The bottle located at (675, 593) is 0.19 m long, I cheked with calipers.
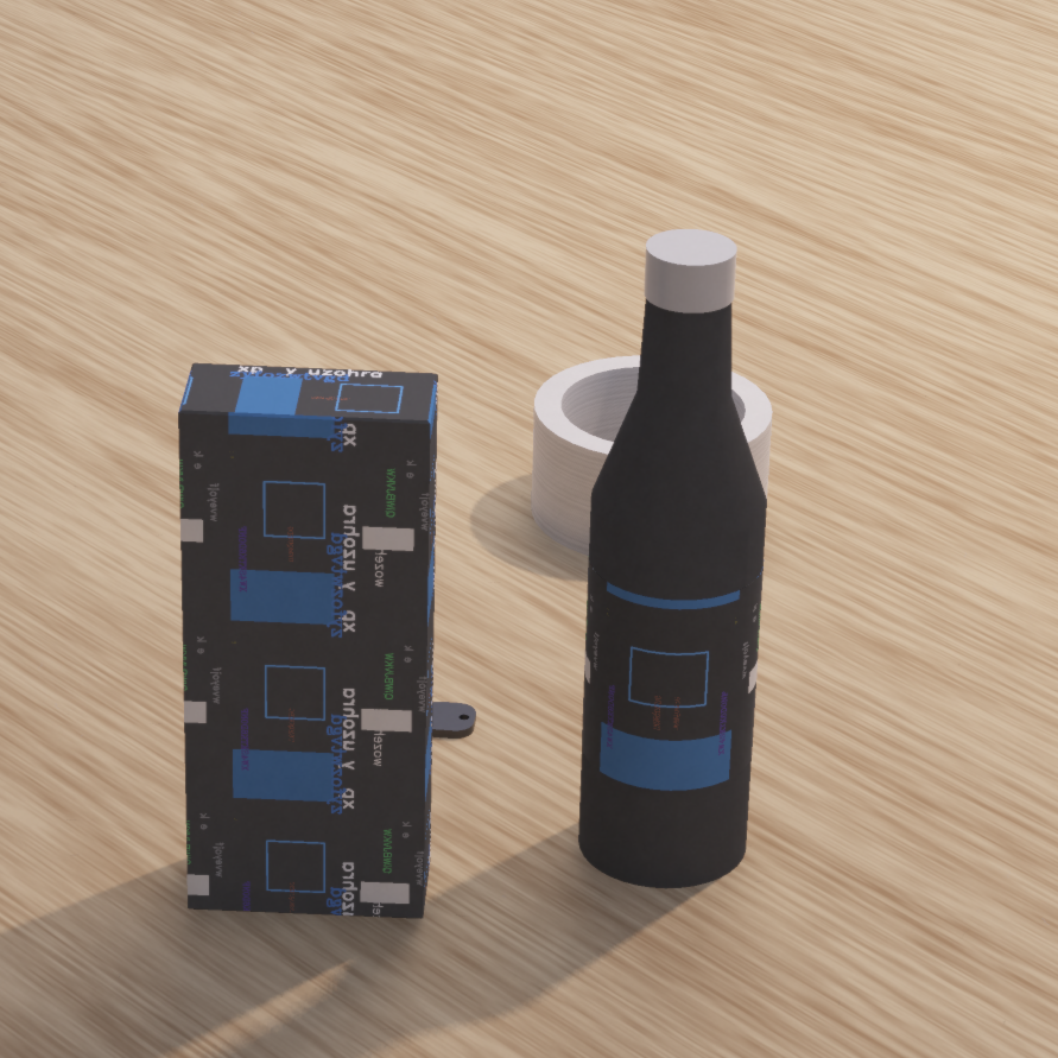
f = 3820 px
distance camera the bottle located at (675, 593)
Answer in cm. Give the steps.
Actual size: about 19.0 cm (given)
Endpoints: (662, 888), (690, 229)
Size in pixels = sqrt((690 - 662)^2 + (888 - 229)^2) = 660 px
Depth = focal length * actual size / size in pixels = 3820 * 19.0 / 660 = 110.0 cm
